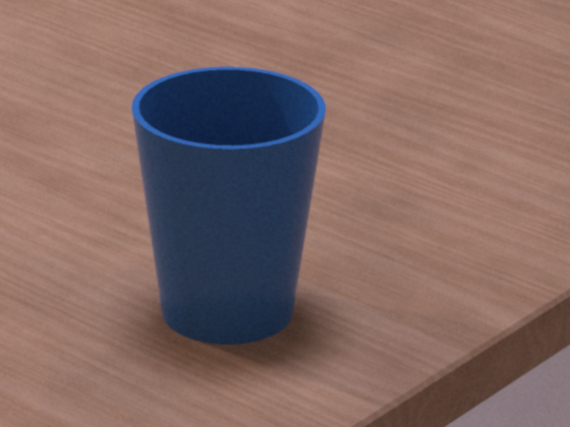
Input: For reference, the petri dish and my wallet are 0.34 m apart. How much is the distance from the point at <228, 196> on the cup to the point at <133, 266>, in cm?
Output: roughly 11.6 centimetres
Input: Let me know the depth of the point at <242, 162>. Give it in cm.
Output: roughly 105.8 centimetres
